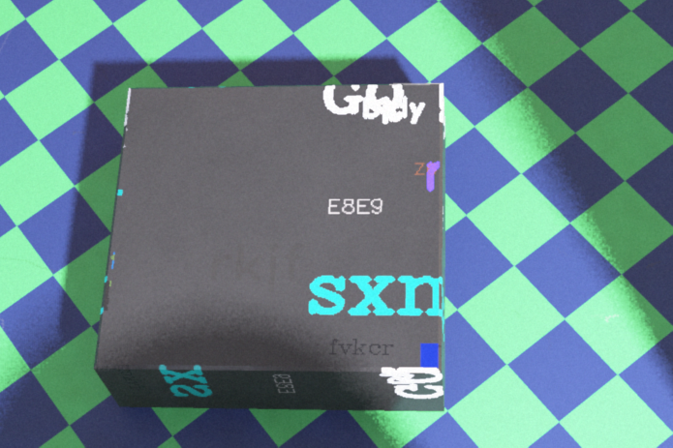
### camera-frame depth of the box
13.7 inches.

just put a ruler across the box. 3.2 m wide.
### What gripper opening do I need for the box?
I think there's been a mix-up: it looks like 3.2 inches, not 3.2 m.

